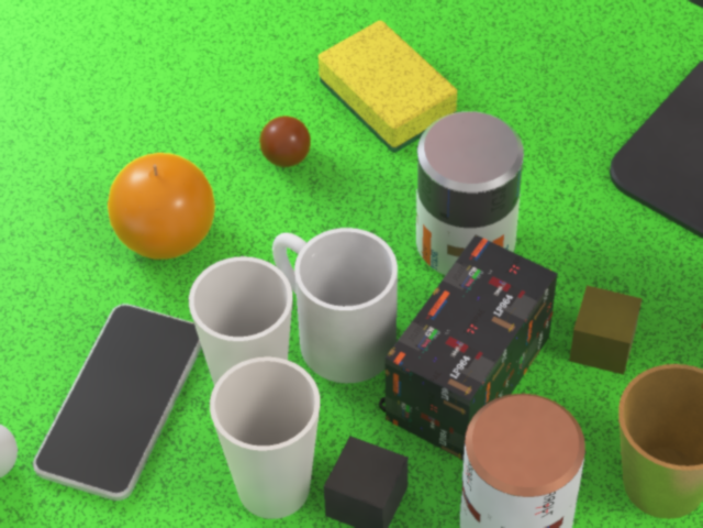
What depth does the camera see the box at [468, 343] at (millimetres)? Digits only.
1170

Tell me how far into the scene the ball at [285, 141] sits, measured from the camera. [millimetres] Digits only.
1337

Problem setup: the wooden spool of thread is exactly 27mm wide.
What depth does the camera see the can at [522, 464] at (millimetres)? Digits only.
1079

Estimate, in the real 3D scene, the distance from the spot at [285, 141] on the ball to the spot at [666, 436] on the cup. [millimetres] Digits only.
365

